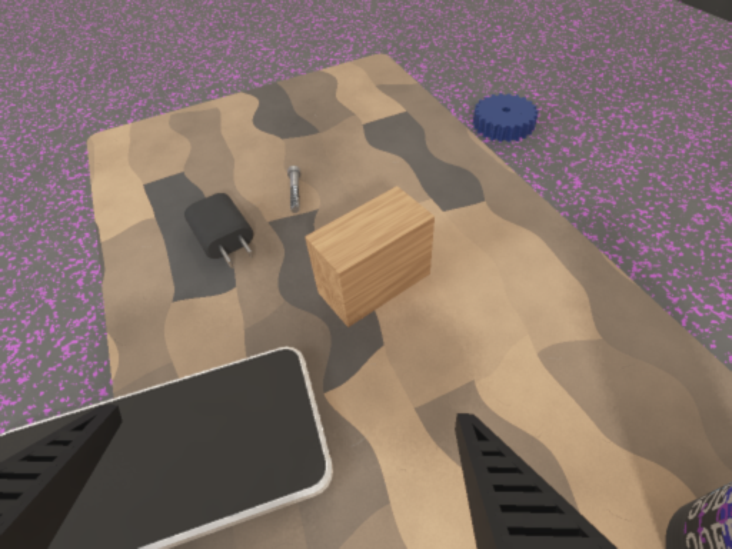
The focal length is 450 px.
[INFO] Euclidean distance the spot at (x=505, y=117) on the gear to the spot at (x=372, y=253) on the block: 19 cm
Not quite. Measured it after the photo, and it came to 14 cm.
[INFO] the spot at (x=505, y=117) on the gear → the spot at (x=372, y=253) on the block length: 14 cm
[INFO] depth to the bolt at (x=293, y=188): 23 cm
